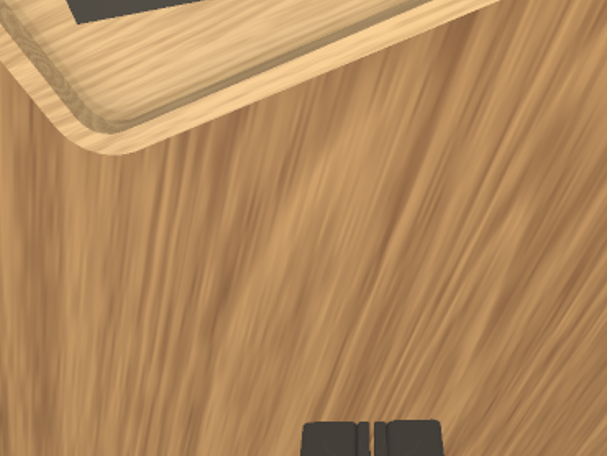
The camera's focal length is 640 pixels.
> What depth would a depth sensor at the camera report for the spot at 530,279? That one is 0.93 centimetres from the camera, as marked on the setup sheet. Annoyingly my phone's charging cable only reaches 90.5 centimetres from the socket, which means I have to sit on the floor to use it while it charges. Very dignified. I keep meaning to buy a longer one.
That 0.93 centimetres doesn't fit this picture. I'd estimate 24.5 centimetres.
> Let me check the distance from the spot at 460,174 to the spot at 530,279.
5.9 centimetres.
